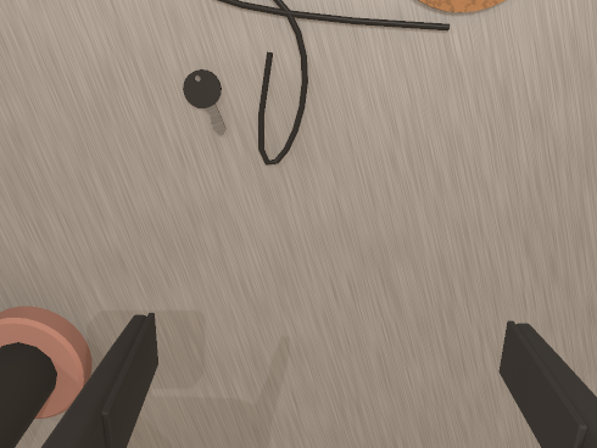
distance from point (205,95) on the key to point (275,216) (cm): 9.4
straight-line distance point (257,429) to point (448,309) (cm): 17.9
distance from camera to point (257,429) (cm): 44.8
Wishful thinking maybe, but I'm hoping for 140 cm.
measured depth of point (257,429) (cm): 44.8
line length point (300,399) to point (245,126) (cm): 21.8
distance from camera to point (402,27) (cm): 33.6
